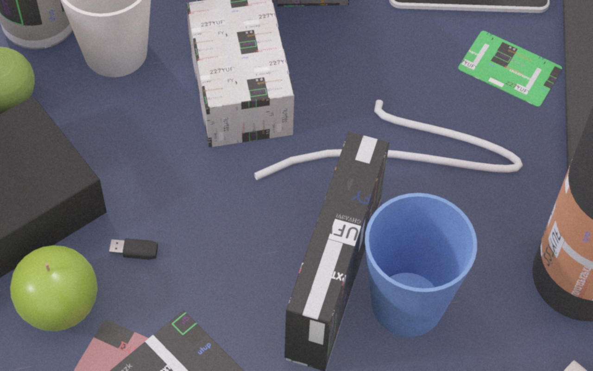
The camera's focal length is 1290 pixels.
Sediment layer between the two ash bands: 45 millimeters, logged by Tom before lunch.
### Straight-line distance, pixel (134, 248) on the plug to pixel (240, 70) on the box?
183 millimeters

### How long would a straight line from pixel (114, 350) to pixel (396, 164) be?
305 millimeters

